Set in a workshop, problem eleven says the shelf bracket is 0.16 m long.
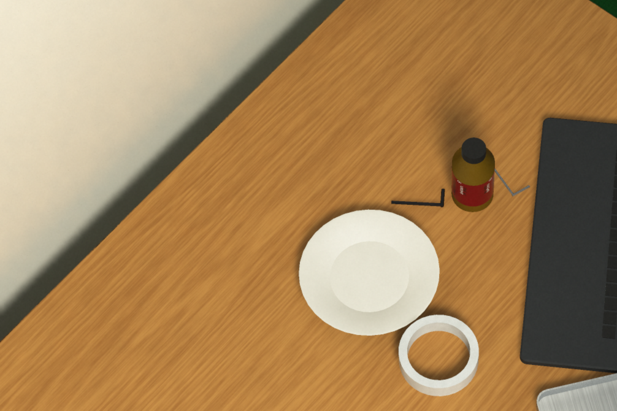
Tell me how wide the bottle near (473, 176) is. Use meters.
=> Approximately 0.05 m.
